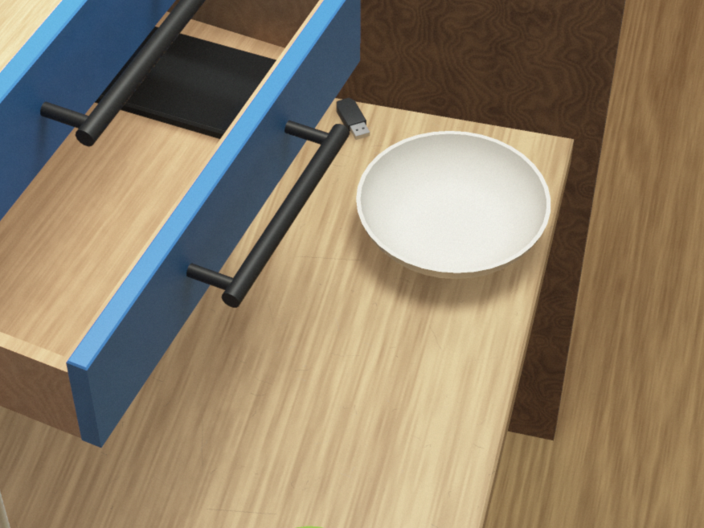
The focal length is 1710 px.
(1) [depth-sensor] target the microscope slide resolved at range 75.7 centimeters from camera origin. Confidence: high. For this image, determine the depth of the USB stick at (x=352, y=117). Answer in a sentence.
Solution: Its depth is about 132.5 centimeters.
